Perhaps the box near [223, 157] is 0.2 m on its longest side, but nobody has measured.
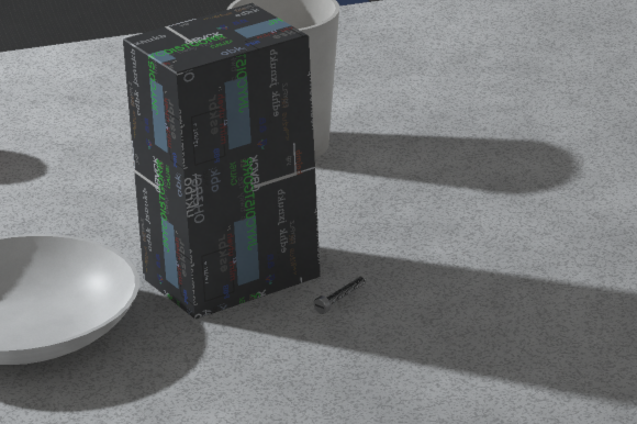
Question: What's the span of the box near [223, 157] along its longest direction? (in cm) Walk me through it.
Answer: Distance from the camera: about 165.8 cm
Endpoints: (213, 13), (238, 303)
Size in pixels = sqrt((238 - 213)^2 + (303 - 13)^2) = 291 px
Focal length: about 2530 px
Physical size = distance from the camera * size in pixels / focal length = 165.8 * 291 / 2530 = 19.1 cm
